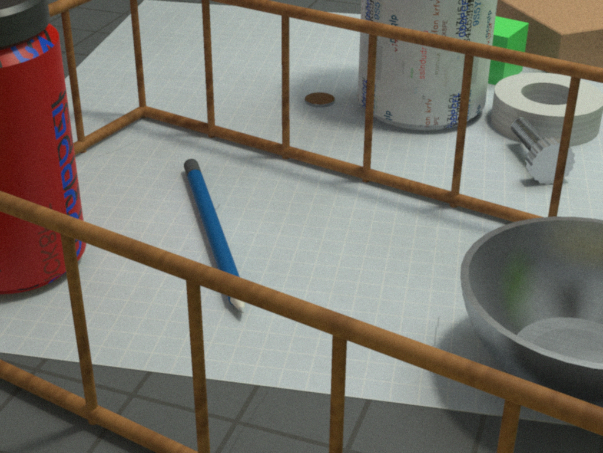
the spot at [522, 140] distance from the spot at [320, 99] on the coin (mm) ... 130
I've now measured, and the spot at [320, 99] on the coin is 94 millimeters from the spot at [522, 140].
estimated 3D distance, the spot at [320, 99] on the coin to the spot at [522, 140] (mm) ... 94
